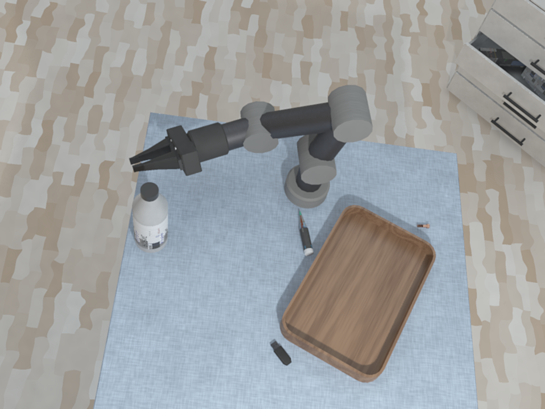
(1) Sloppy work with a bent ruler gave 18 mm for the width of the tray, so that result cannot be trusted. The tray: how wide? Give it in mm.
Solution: 200 mm
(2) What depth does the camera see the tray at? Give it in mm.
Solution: 1277 mm
